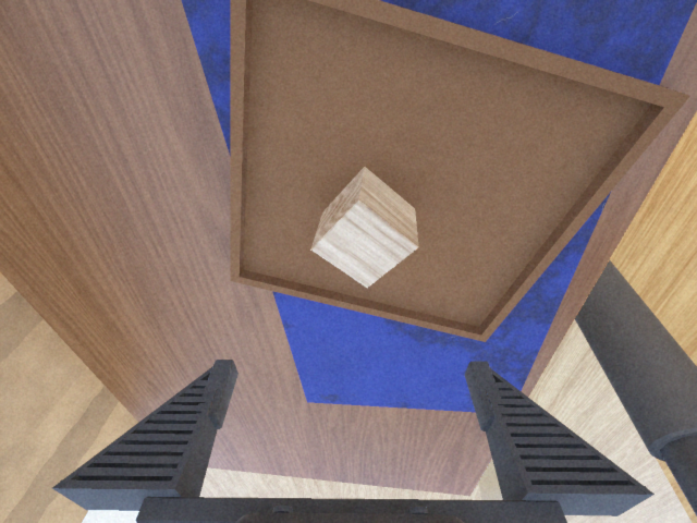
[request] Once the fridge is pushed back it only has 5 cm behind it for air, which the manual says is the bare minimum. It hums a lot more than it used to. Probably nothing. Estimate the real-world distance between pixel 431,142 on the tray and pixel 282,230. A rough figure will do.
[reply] 12 cm
